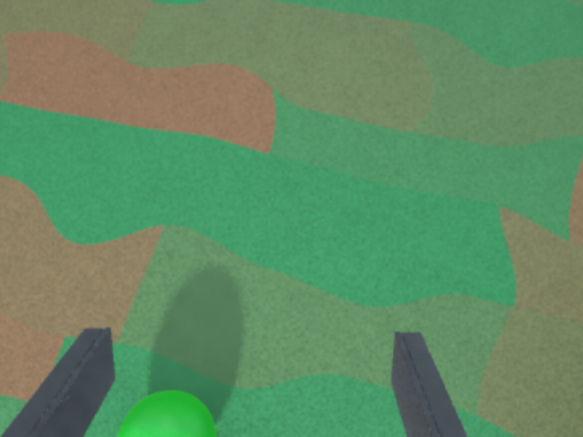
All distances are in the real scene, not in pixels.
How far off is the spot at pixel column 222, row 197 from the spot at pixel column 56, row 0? Estimated: 158 mm.
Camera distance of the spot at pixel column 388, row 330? That's 250 mm.
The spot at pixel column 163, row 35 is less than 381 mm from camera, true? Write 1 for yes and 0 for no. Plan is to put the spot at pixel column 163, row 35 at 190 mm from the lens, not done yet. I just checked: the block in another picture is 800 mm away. 1.
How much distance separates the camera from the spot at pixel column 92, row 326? Approximately 253 mm.
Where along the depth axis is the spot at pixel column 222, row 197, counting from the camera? 270 mm or so.
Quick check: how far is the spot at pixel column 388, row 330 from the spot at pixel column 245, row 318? Looks like 68 mm.
